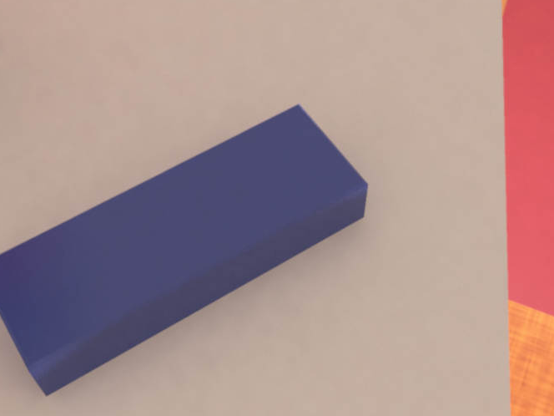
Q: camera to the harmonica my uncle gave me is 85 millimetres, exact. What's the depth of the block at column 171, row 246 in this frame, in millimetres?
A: 229
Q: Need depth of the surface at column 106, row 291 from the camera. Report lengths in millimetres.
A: 221
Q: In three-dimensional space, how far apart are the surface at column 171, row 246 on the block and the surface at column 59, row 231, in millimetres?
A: 32
